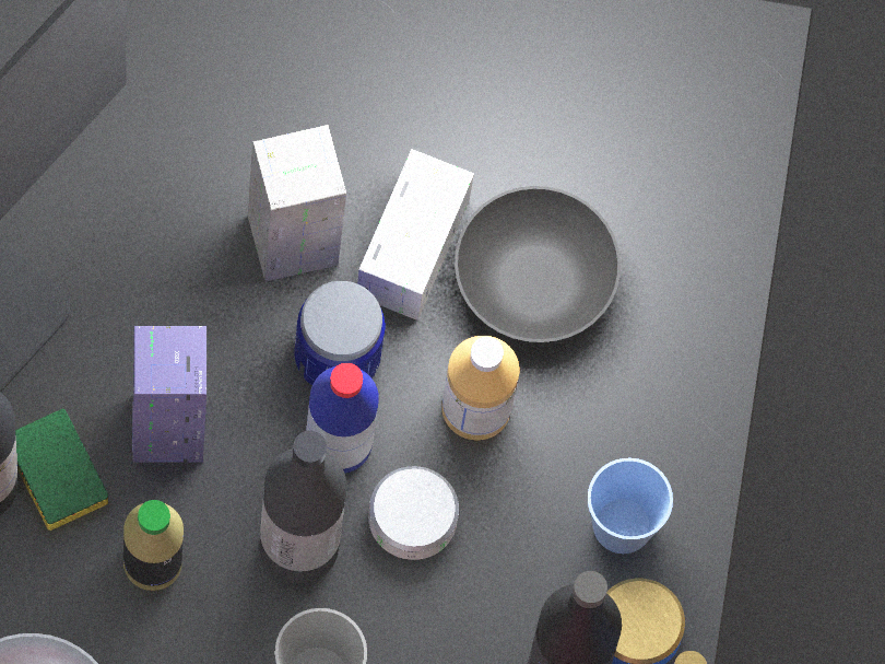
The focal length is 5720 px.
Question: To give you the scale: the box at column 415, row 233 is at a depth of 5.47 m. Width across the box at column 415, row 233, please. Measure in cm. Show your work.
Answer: Distance from the camera = 547.0 cm (from the question)
Edge pixels: (381, 220), (448, 249)
Span in the image = sqrt((448 - 381)^2 + (249 - 220)^2) = 73 px
Physical span = distance from the camera * span in the image / focal length = 547.0 * 73 / 5720 = 7.0 cm
